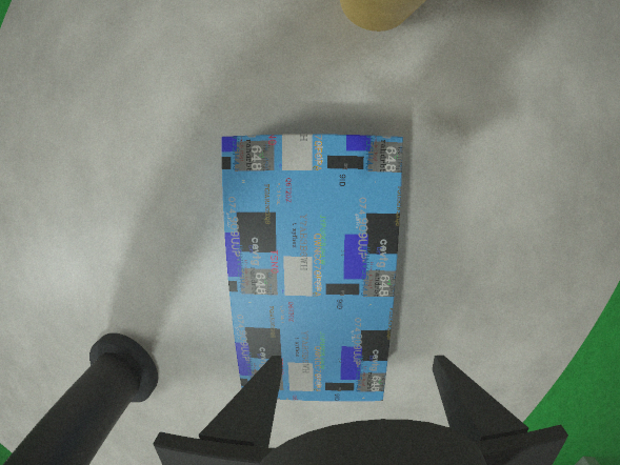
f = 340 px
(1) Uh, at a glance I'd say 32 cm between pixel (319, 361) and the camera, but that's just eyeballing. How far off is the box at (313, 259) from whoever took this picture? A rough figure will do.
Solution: 25 cm.
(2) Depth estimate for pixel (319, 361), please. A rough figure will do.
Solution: 27 cm.
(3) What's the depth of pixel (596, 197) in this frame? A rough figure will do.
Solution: 27 cm.
